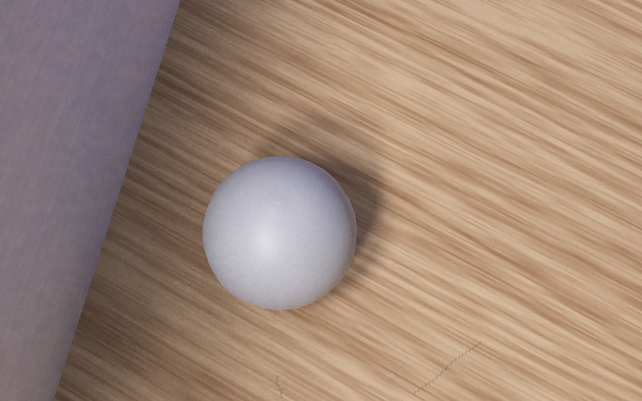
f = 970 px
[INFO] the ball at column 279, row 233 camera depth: 33 centimeters
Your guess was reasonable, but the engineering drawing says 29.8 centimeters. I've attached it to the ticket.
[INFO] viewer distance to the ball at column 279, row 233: 29.8 centimeters
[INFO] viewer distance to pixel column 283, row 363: 33.3 centimeters
